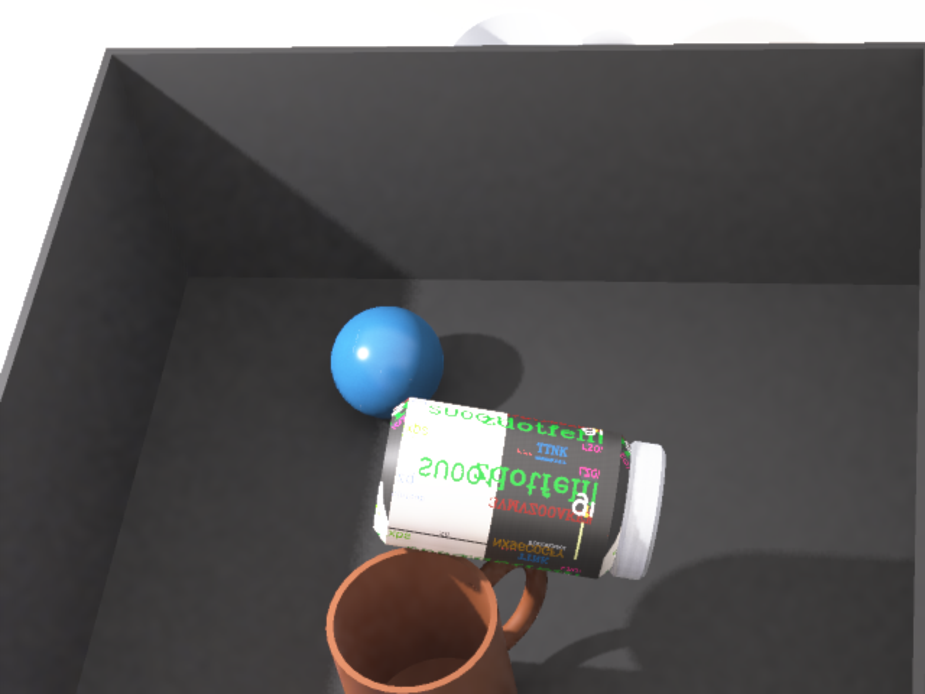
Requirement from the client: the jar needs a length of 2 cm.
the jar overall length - 12 cm
